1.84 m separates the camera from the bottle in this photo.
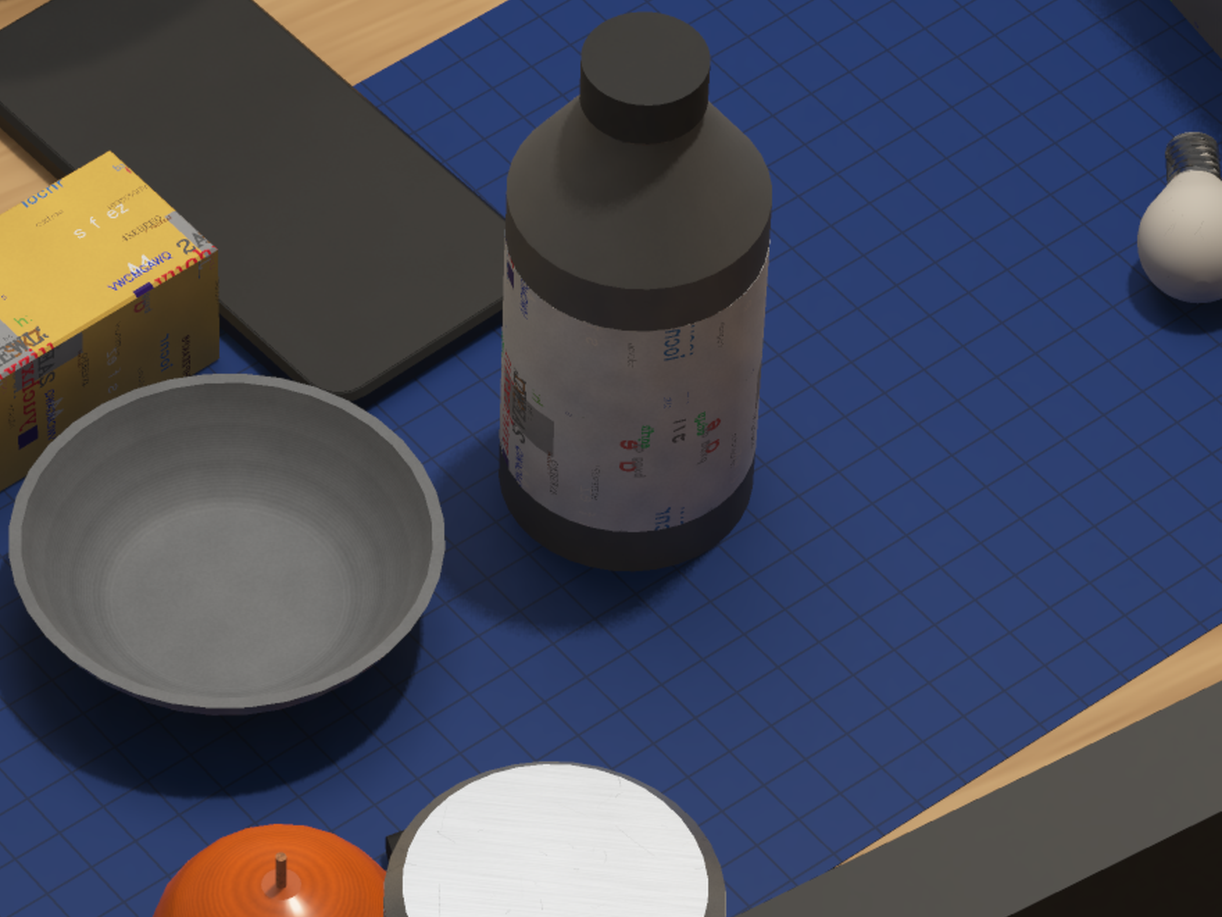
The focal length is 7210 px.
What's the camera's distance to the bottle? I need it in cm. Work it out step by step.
Depth ≈ 184.0 cm (your figure)
So the depth is 184.0 cm.
